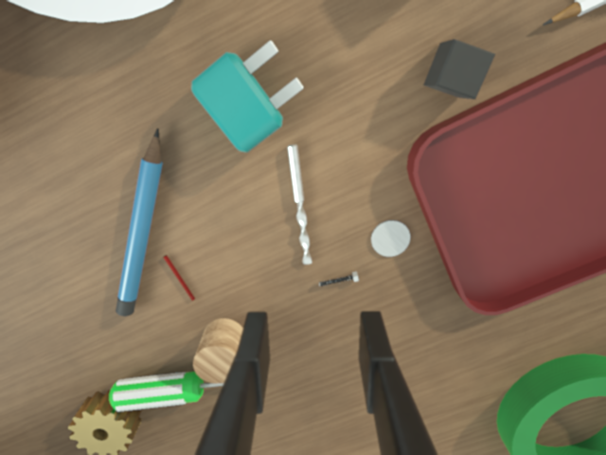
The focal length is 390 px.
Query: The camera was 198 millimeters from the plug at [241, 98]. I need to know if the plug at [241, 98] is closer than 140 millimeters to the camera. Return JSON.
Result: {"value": false}
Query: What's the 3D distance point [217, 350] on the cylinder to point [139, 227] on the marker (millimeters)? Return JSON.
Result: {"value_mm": 90}
